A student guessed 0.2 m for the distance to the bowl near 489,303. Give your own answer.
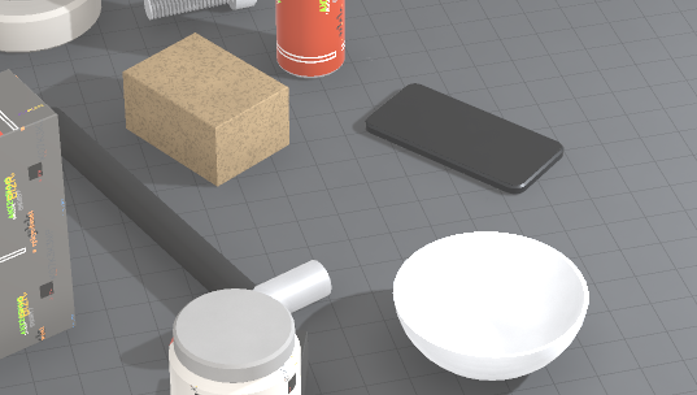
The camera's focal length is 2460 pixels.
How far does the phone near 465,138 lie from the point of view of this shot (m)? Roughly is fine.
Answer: 1.8 m.
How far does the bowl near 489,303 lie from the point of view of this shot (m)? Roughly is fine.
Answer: 1.7 m.
